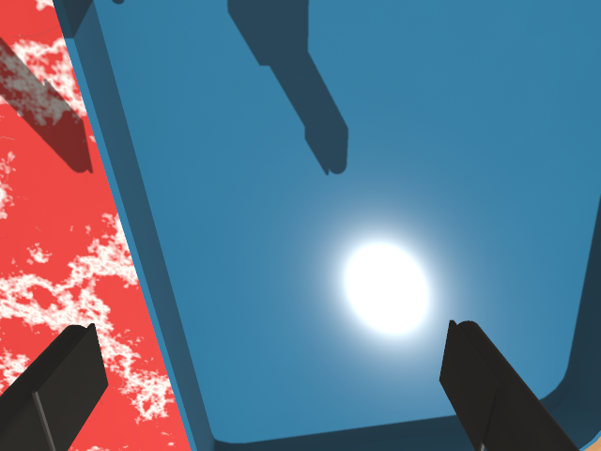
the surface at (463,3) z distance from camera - 14 cm
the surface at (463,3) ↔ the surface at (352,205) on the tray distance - 9 cm
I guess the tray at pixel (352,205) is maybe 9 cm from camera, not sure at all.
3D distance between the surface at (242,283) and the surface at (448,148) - 11 cm
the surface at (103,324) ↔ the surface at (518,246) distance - 21 cm
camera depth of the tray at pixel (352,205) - 16 cm
